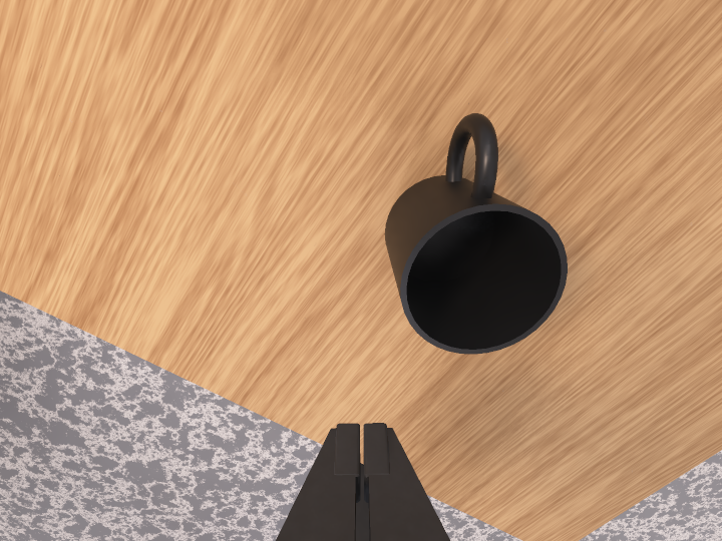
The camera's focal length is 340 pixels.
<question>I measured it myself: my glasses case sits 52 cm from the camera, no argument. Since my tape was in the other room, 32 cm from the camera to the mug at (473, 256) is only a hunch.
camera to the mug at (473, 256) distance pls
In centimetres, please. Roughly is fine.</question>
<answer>25 cm or so.</answer>
